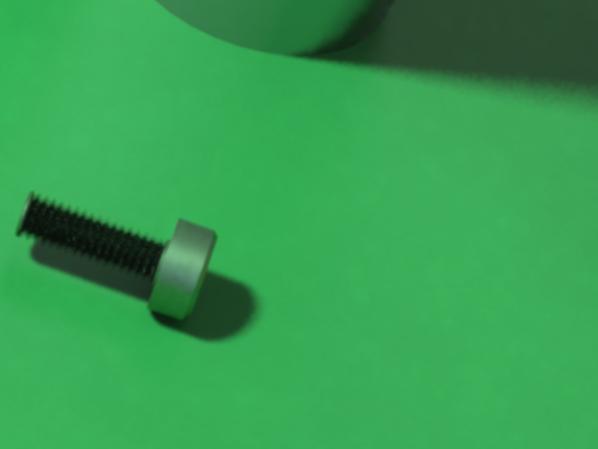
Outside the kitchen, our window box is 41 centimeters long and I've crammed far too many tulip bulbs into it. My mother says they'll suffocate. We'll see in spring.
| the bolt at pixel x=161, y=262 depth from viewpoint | 38.6 centimeters. |
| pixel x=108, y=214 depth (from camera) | 40.5 centimeters. |
